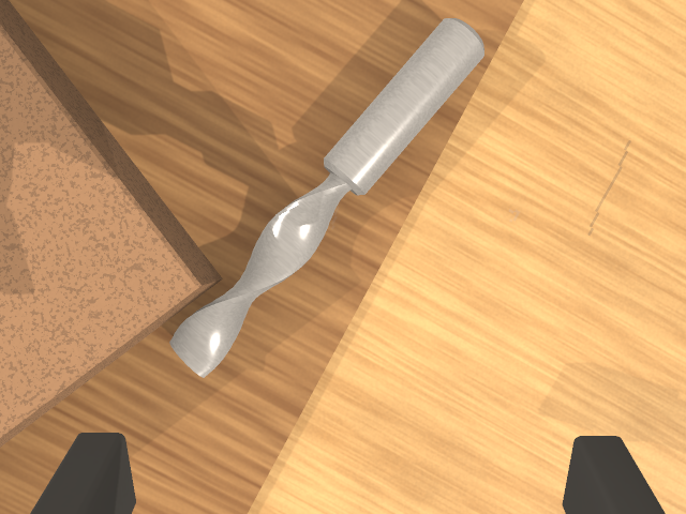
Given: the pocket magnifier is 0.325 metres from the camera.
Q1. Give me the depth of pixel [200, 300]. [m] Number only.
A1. 0.156

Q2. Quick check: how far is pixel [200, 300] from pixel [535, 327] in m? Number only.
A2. 0.084

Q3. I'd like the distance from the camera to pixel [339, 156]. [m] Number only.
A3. 0.143

